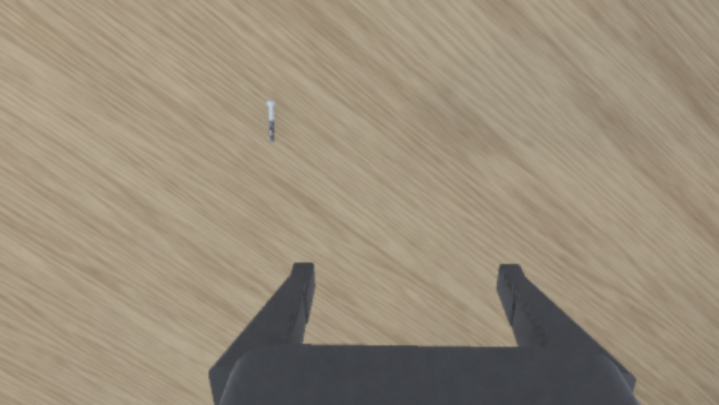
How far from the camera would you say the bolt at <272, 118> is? 33.1 cm
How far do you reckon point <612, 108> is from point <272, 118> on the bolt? 24.7 cm
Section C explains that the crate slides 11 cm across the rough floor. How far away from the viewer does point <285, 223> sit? 37.1 cm
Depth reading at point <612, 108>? 32.7 cm
